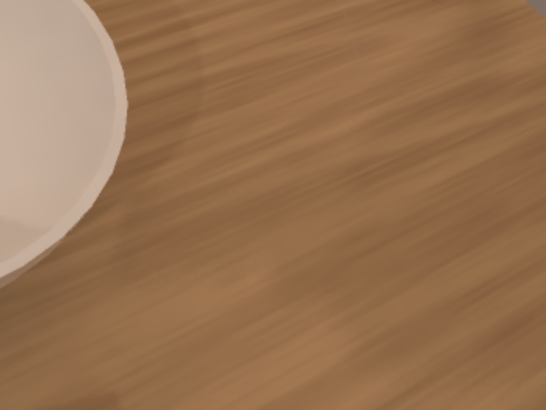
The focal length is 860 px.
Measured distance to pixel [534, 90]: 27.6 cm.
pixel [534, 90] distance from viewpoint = 27.6 cm
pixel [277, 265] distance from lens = 20.8 cm
